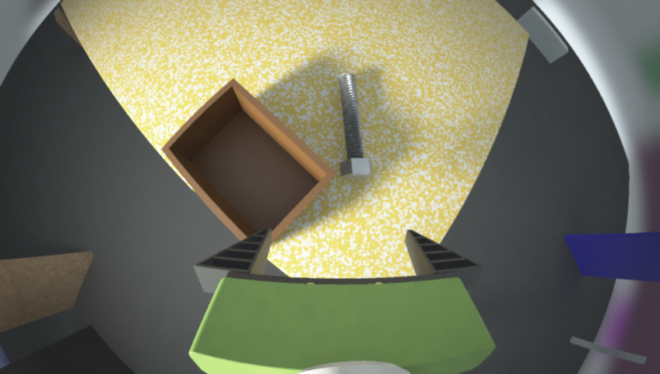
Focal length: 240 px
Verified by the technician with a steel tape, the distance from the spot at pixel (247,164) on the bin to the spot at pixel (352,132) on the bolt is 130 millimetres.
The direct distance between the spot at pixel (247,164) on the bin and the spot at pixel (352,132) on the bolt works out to 130 millimetres.
